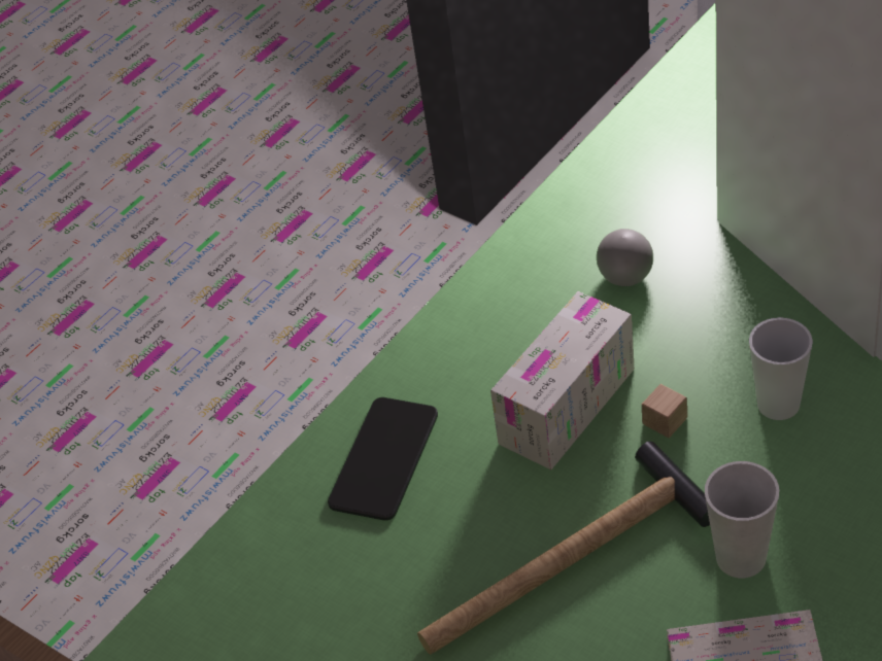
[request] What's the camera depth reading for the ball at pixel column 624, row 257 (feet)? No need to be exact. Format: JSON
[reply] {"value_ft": 7}
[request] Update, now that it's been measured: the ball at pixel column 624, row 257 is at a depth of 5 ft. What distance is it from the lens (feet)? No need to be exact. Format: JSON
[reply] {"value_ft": 5}
